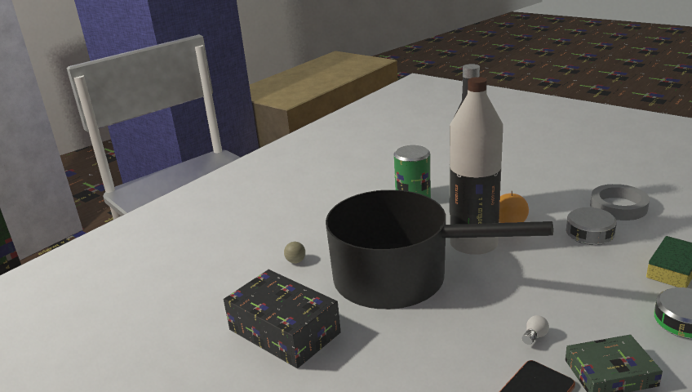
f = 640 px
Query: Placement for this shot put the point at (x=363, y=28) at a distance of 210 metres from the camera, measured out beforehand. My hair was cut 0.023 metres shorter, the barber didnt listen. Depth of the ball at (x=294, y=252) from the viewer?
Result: Somewhere near 1.147 metres.
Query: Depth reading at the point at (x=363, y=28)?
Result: I think there's been a mix-up: it looks like 4.579 metres, not 210 metres.
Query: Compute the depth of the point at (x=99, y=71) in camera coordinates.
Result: Maybe 1.825 metres.
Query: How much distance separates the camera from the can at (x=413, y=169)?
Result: Estimated at 1.28 metres.
